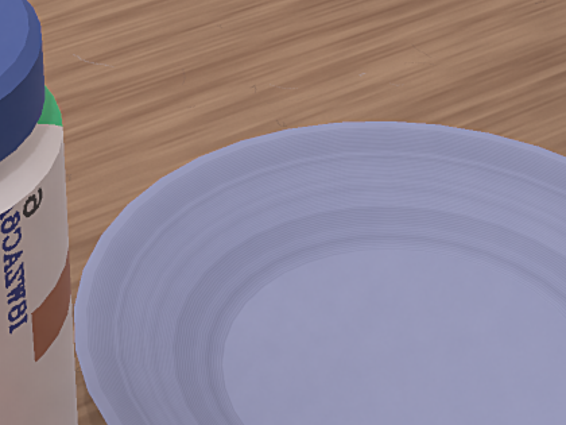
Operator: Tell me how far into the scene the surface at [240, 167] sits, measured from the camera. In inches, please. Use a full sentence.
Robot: The distance between the lens and the surface at [240, 167] is 17.7 in.
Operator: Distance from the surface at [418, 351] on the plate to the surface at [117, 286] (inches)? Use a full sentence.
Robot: The segment joining the surface at [418, 351] on the plate and the surface at [117, 286] has a length of 3.2 in.
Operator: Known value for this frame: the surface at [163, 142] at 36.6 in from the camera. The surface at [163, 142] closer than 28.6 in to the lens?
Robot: no
